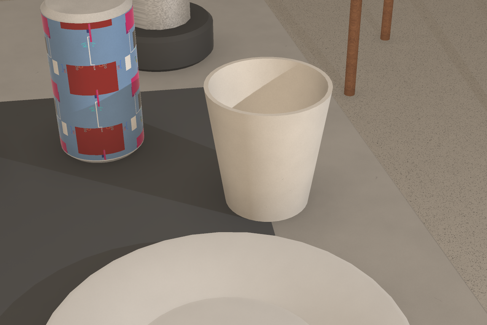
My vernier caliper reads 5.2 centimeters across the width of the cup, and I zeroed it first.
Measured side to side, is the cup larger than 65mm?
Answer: No
